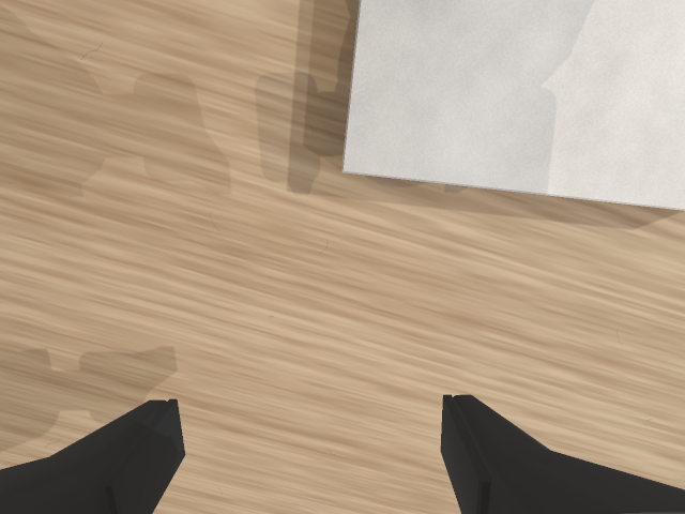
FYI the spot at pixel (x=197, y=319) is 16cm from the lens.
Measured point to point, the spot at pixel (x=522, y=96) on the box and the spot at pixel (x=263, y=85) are 9cm apart.
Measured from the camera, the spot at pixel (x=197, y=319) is 16cm away.
